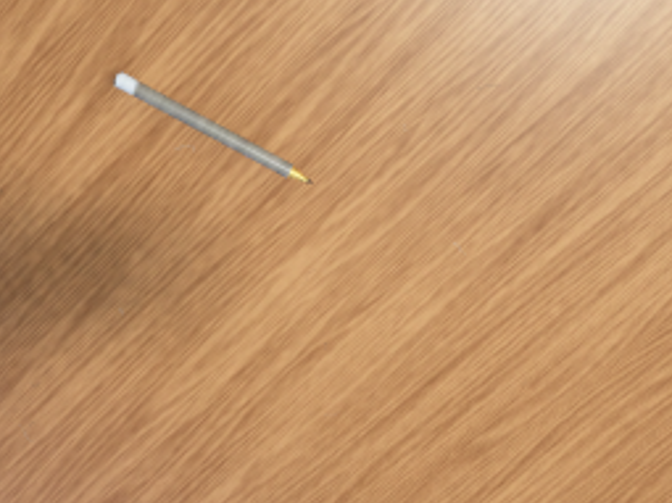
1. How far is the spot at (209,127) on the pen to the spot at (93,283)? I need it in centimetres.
Somewhere around 10.2 cm.
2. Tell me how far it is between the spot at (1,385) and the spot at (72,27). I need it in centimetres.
That's roughly 19.1 cm.
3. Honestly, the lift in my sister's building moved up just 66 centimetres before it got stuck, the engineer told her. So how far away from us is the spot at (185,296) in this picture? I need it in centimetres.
46.6 cm from the camera.
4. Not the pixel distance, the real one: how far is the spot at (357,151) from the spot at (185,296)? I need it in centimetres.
Estimated: 11.3 cm.
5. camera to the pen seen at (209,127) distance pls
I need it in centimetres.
It's 42.8 cm away.
